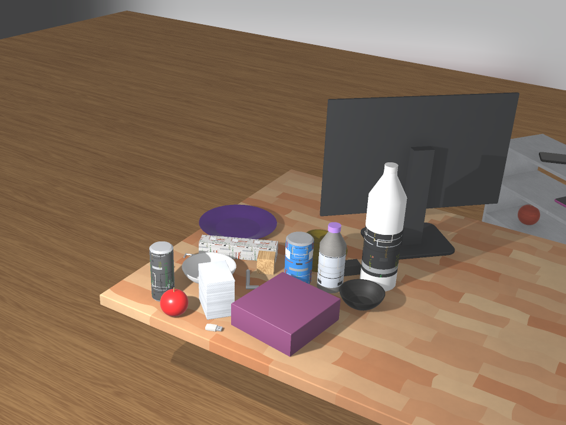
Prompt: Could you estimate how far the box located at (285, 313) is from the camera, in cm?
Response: 151cm

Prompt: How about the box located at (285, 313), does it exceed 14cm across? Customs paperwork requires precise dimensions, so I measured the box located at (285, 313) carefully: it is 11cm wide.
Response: No

